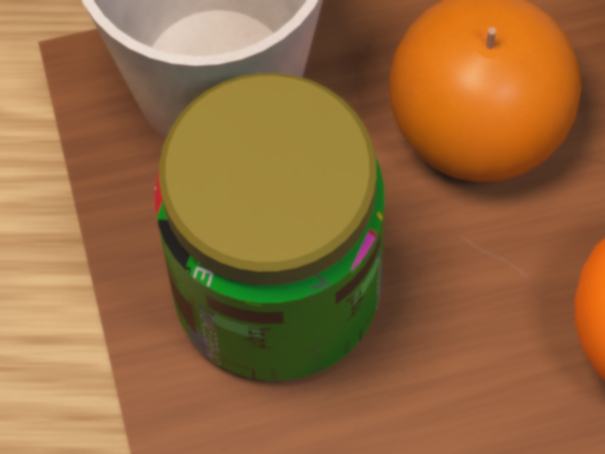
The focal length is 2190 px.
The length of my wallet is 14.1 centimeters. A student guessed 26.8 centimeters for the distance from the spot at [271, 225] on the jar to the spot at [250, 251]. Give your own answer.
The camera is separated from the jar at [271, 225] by 62.2 centimeters.
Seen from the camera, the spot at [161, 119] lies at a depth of 71.4 centimeters.
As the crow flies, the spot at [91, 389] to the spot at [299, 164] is 12.4 centimeters.
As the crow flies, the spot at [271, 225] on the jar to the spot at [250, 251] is 1 centimeter.
